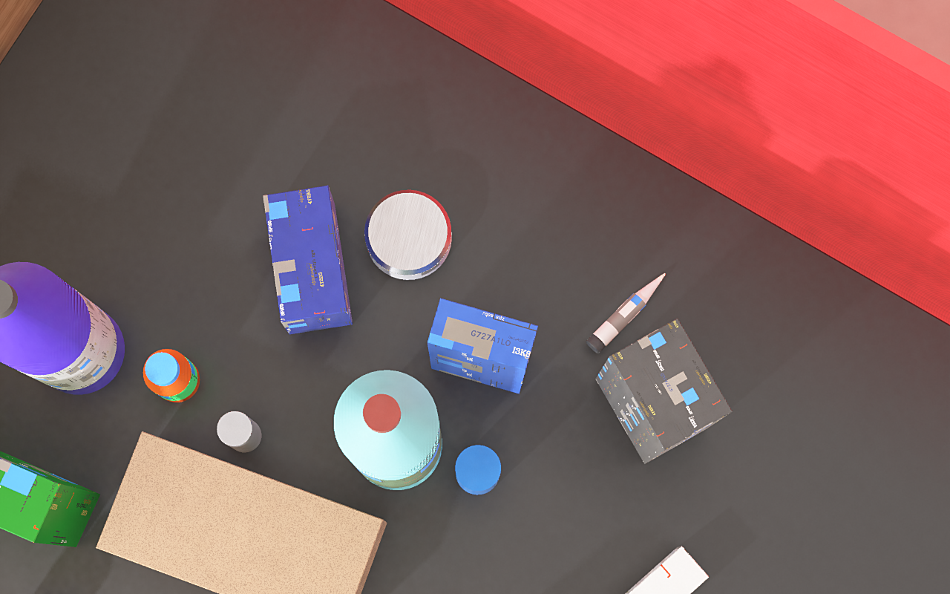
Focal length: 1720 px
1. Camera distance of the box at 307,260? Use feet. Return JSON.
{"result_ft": 5.3}
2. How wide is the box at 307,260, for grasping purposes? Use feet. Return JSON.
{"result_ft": 0.2}
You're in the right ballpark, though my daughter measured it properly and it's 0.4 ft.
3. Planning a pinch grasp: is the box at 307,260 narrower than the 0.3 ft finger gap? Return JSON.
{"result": false}
